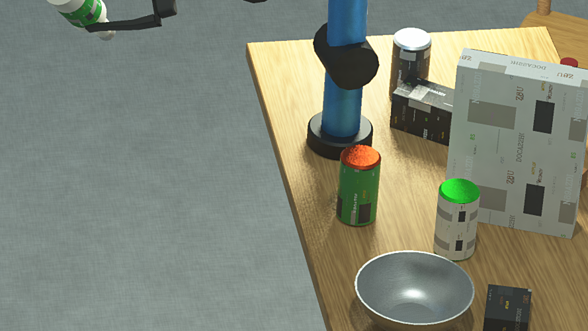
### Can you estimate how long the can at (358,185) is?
0.13 m

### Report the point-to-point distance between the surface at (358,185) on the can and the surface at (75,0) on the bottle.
0.57 m

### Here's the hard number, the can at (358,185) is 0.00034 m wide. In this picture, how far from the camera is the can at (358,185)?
5.05 m

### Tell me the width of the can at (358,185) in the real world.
I think there's been a mix-up: it looks like 0.06 m, not 0.00034 m.

